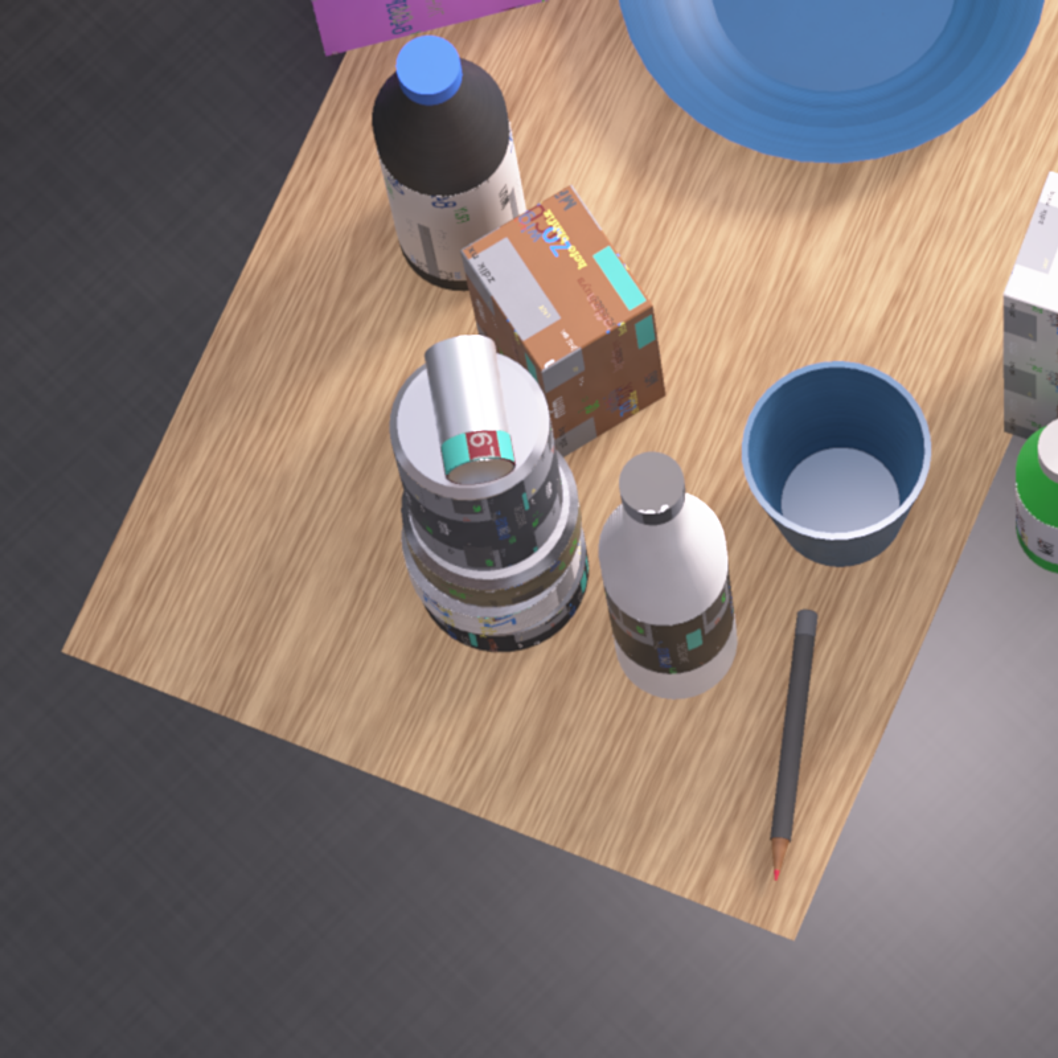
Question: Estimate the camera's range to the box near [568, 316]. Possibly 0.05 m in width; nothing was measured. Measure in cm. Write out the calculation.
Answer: True size ≈ 7.3 cm
Edge pixels: (510, 358), (632, 276)
Size in pixels = √((632 - 510)² + (358 - 276)²) = 147 px
Focal length ≈ 6550 px
Distance from the camera = focal length × true size / size in pixels = 6550 × 7.3 / 147 = 325.3 cm
